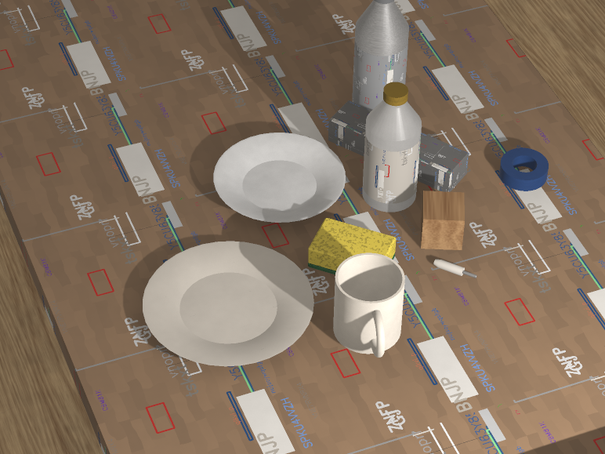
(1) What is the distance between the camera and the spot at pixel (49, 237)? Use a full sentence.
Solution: The camera sees the spot at pixel (49, 237) at a depth of 2.23 m.
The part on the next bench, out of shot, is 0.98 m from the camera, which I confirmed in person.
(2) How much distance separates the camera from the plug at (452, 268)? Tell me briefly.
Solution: The plug at (452, 268) is at a depth of 2.19 m.
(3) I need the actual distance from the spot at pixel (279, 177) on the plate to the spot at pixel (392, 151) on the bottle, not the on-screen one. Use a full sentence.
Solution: The distance from the spot at pixel (279, 177) on the plate to the spot at pixel (392, 151) on the bottle is 0.18 m.
